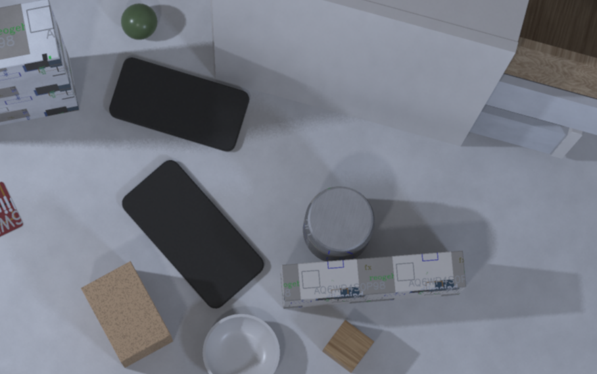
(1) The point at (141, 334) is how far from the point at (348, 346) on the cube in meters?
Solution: The distance is about 0.22 m.
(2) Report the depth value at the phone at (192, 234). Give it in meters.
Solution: 2.5 m.
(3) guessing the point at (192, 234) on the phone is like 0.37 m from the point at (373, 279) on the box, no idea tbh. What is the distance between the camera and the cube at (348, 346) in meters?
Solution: Looks like 2.46 m.
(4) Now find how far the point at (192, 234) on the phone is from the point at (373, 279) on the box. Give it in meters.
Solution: I'd say 0.21 m.
